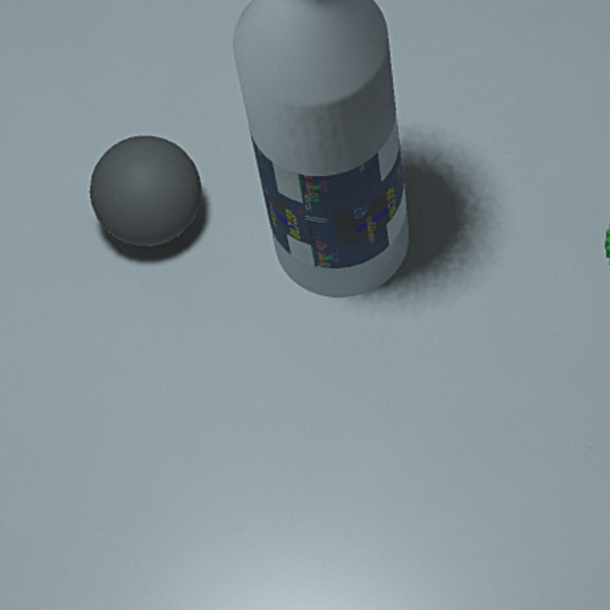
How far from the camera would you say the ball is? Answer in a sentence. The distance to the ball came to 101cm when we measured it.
The camera depth at the ball is 101cm.
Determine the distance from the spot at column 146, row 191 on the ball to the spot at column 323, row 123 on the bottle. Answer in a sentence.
Going straight from the spot at column 146, row 191 on the ball to the spot at column 323, row 123 on the bottle covers 14cm.
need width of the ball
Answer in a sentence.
The width of the ball is 5cm.
